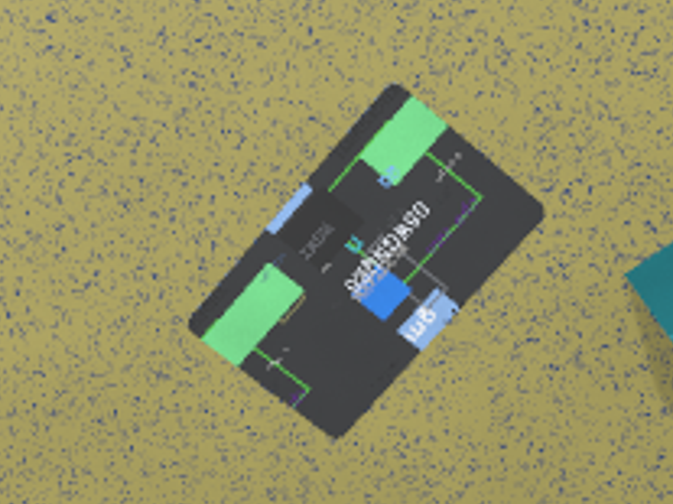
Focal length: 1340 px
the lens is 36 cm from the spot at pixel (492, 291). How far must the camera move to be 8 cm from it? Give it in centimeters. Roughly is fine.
28 cm
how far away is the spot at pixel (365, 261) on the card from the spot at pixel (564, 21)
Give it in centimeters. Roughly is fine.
about 8 cm
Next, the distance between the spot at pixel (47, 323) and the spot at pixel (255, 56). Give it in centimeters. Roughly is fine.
about 9 cm
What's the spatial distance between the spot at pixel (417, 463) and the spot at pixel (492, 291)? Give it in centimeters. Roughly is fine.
about 5 cm
